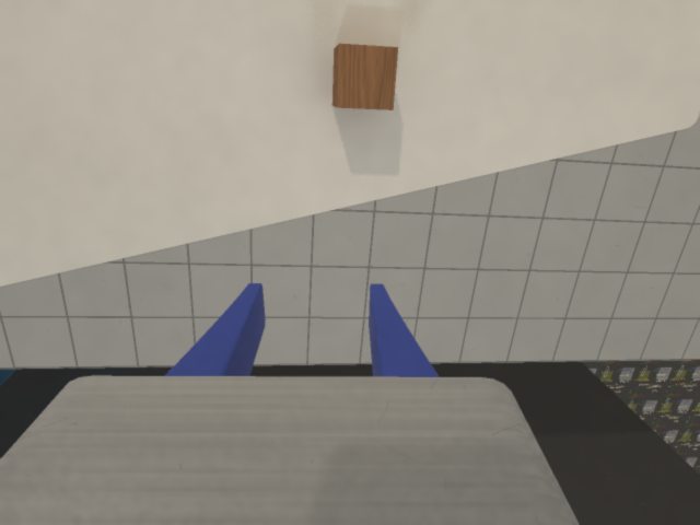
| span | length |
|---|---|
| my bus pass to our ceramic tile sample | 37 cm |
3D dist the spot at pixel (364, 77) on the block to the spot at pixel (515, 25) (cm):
10.8
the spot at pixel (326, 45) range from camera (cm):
25.3
